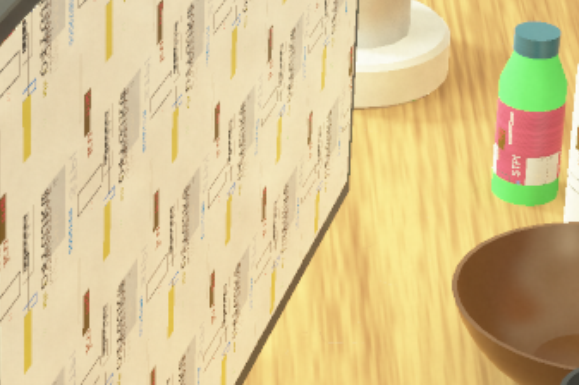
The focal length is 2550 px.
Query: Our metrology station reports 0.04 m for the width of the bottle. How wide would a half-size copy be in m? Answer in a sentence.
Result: That comes to 0.02 m.
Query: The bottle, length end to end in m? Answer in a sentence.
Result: The true length of the bottle, not its pixel size, is 0.11 m.
